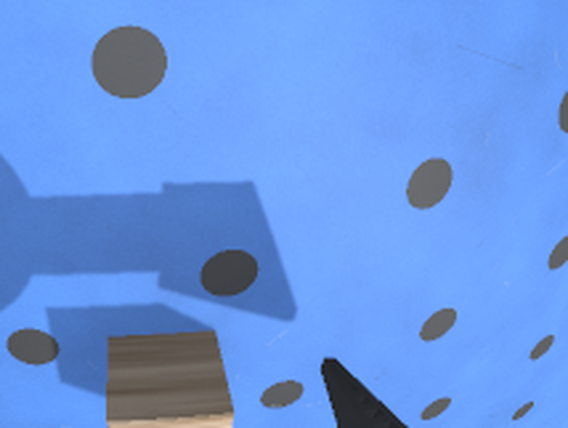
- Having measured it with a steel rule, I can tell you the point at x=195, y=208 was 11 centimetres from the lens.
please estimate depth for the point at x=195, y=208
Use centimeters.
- 11 cm
